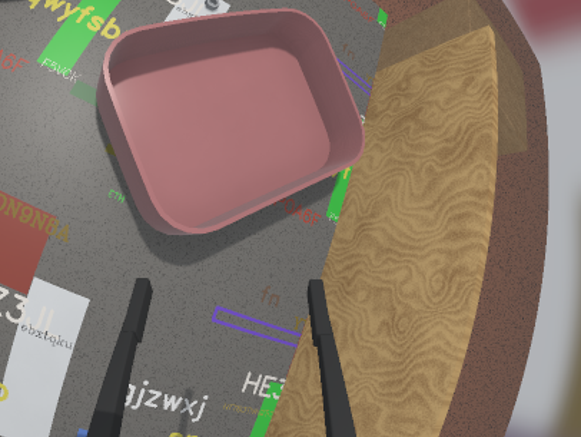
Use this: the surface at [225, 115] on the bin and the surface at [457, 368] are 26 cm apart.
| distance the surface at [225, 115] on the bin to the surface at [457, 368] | 26 cm |
